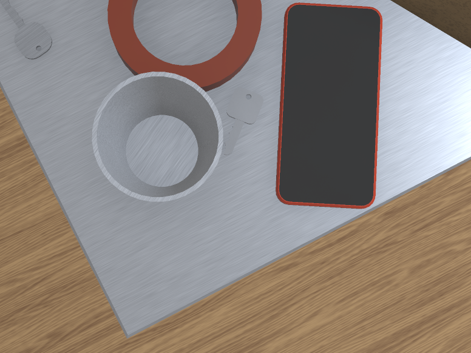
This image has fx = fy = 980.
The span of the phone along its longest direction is 14.7cm.
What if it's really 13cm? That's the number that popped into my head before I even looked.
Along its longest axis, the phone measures 14.7cm.
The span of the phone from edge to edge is 7.2cm.
